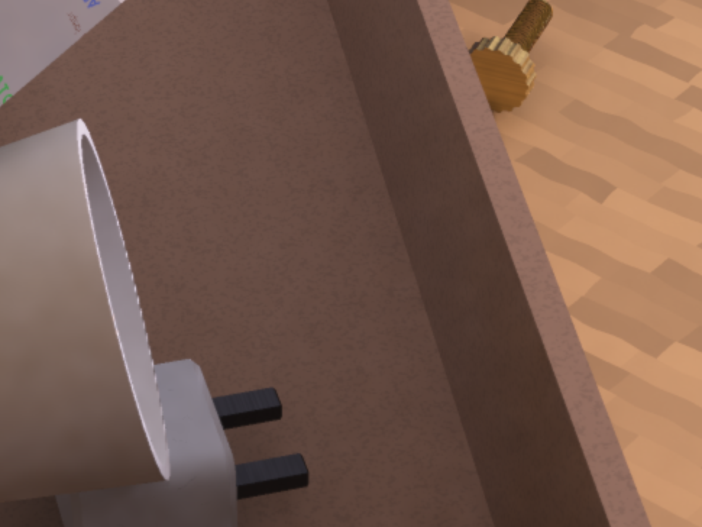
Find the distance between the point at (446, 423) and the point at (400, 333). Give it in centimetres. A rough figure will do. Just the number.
3
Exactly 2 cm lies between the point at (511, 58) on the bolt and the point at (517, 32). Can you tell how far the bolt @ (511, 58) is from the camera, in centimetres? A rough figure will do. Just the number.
69
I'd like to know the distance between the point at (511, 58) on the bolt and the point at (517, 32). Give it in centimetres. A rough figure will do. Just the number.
2
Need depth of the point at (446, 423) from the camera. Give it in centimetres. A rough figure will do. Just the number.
59
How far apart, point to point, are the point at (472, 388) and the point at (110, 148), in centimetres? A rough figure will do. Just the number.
15
